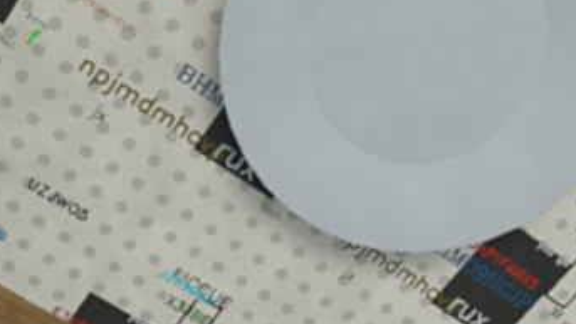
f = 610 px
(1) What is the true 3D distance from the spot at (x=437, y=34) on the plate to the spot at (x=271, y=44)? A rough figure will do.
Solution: 0.1 m
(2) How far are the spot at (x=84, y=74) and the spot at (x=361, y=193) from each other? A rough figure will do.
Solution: 0.18 m
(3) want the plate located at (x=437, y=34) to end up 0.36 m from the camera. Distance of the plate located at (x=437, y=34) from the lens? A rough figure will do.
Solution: 0.37 m
